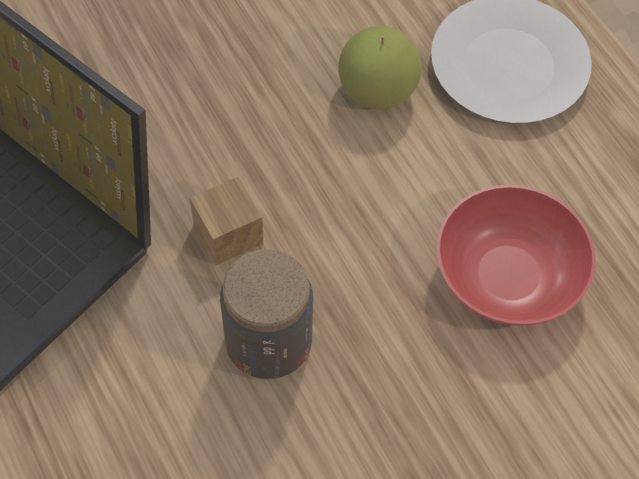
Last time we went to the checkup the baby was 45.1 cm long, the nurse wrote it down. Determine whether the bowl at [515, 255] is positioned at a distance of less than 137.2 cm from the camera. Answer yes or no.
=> yes
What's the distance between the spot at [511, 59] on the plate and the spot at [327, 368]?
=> 39.9 cm
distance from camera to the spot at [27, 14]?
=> 129 cm
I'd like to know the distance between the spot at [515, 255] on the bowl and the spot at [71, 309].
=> 41.8 cm
